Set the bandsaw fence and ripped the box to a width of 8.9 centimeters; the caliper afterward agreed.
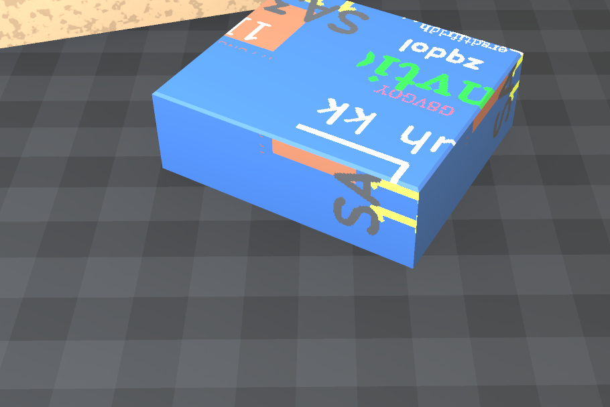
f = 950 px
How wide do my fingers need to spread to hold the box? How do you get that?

True span ≈ 8.9 cm (your figure)
So the width is 8.9 cm.
